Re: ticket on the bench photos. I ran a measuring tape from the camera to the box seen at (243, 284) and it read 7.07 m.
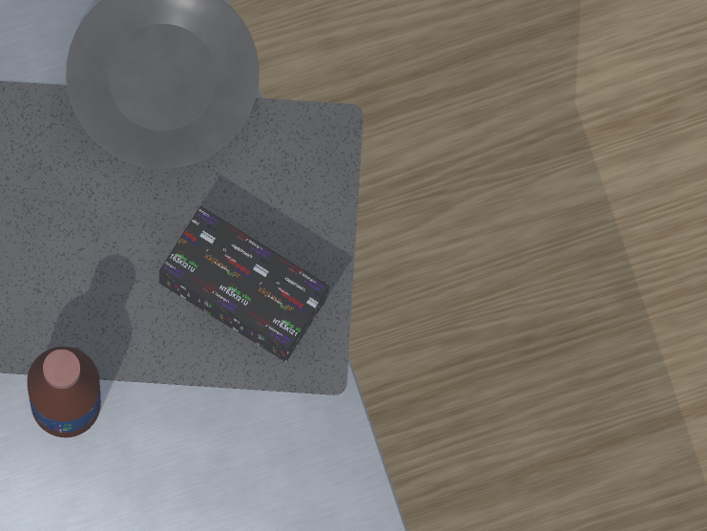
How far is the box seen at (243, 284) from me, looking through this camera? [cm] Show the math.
Depth = 707.0 cm (given)
Answer: 707.0 cm
